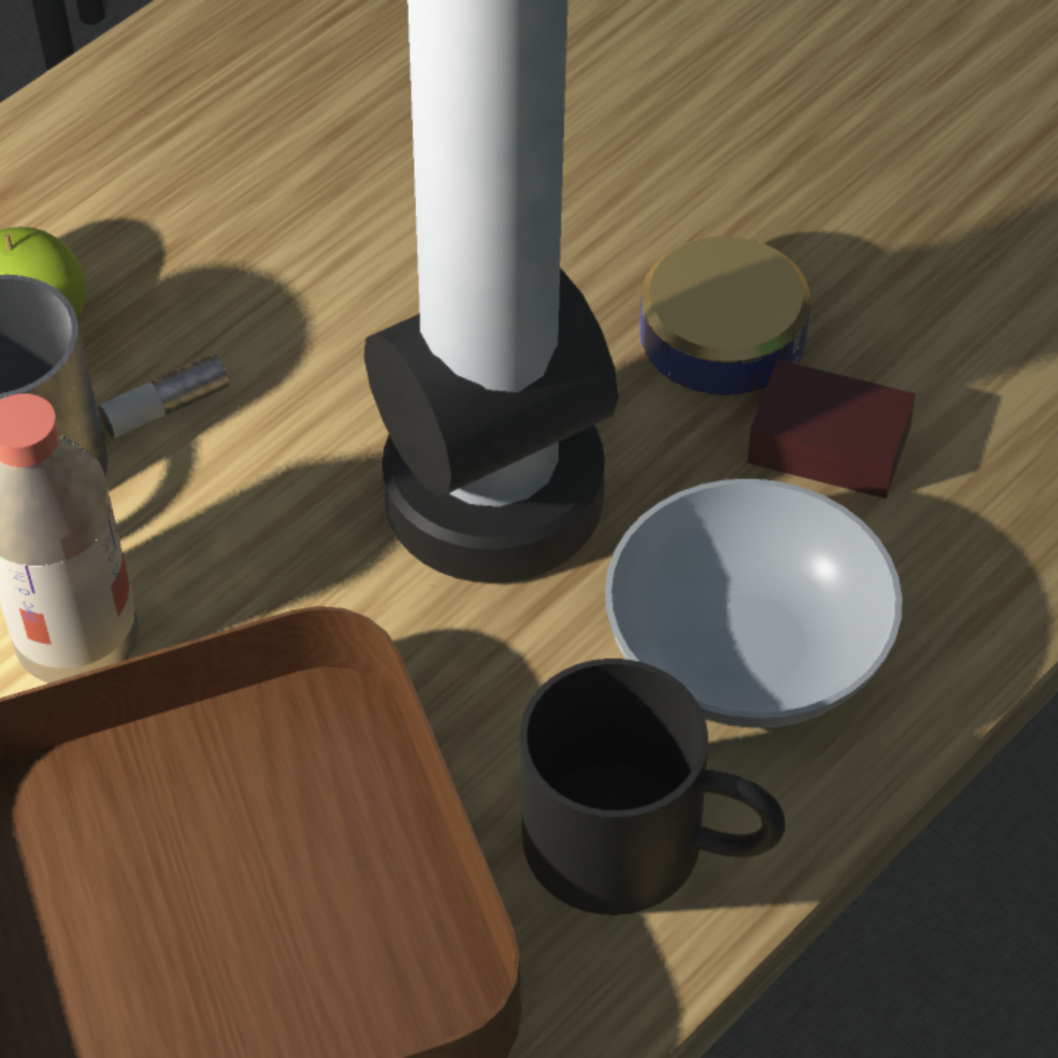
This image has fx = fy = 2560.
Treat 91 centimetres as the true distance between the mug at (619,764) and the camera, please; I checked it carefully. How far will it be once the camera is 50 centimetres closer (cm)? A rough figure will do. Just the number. 41
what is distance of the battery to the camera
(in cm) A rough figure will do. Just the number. 101
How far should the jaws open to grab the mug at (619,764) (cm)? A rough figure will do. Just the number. 7
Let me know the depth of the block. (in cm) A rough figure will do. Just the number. 98
